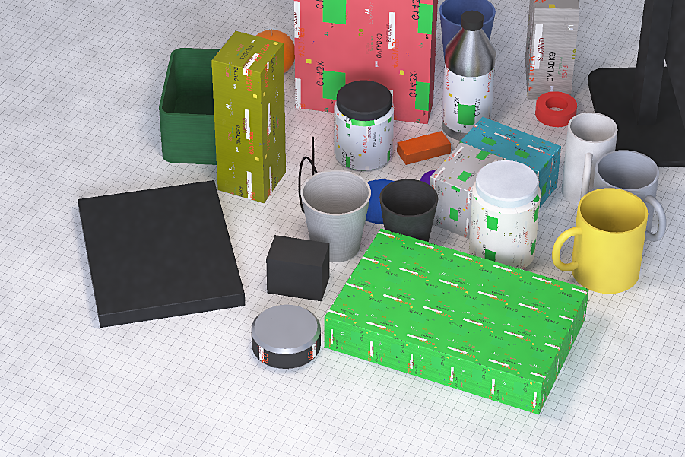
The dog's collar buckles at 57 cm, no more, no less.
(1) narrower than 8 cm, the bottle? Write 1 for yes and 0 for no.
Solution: 1
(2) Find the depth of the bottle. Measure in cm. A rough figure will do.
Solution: 260 cm.
